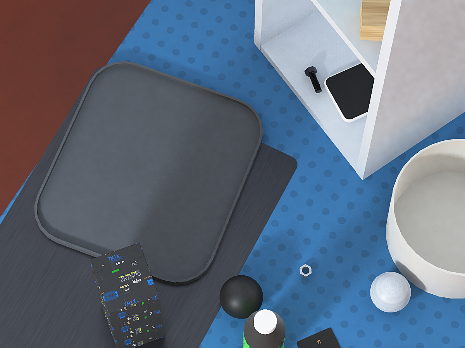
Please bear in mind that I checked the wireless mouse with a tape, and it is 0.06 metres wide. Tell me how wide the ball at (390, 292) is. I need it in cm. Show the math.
Distance ~ 217.9 cm
Opposite edges: (370, 292), (410, 292)
Apparent size = 410 - 370 = 40 px
Focal length ~ 1570 px
True size = distance * apparent size / focal length = 217.9 * 40 / 1570 = 5.6 cm
